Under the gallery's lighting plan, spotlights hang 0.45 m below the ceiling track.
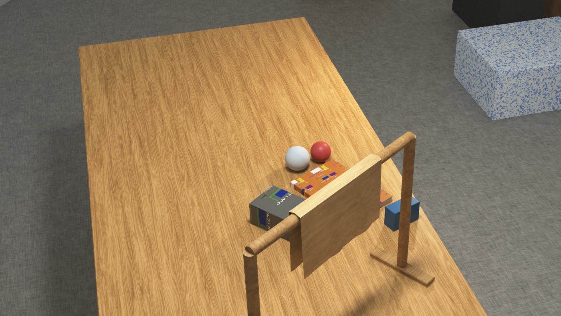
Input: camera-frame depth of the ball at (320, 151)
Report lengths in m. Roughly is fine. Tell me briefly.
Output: I'd say 2.2 m.
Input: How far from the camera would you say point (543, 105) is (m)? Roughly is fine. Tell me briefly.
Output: Roughly 3.8 m from the viewpoint.
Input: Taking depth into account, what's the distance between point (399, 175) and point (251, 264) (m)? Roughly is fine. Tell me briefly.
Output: They're about 0.9 m apart.
